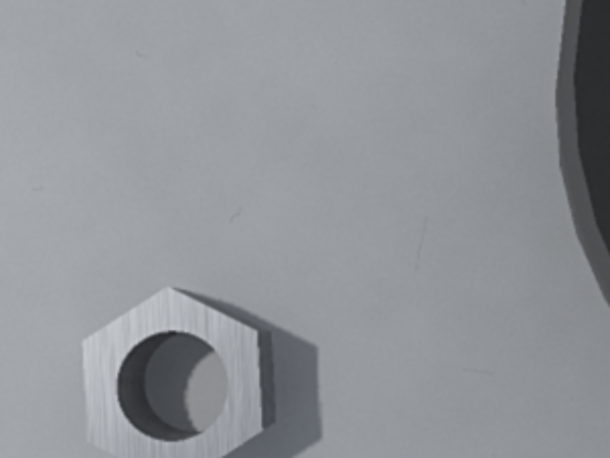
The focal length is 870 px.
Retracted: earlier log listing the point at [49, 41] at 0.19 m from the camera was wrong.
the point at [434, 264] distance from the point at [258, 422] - 0.06 m
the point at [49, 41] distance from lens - 0.23 m
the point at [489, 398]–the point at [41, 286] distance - 0.11 m
